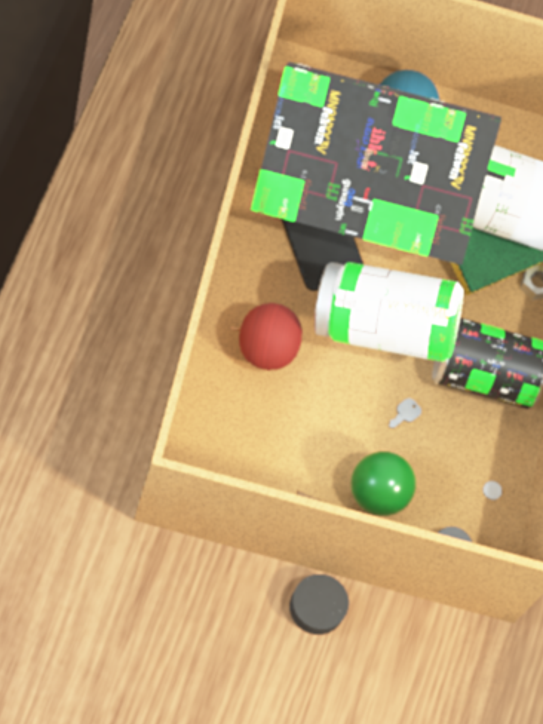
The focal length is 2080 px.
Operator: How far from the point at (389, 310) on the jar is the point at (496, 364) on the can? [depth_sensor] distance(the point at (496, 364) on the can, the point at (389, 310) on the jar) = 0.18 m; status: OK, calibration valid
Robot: 0.18 m
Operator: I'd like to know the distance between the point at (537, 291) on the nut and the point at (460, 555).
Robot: 0.49 m
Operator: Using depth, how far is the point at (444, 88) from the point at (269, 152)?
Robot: 0.41 m
